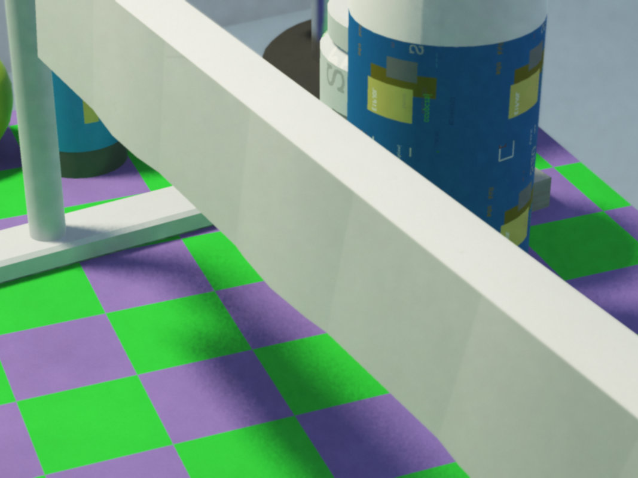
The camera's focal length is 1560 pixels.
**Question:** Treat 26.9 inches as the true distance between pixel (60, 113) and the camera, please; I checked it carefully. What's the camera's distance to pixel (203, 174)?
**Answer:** about 17.6 inches

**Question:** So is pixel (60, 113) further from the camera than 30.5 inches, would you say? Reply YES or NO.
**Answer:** NO

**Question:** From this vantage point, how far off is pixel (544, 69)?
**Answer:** about 112 inches

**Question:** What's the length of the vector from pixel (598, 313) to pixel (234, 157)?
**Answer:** about 5.4 inches

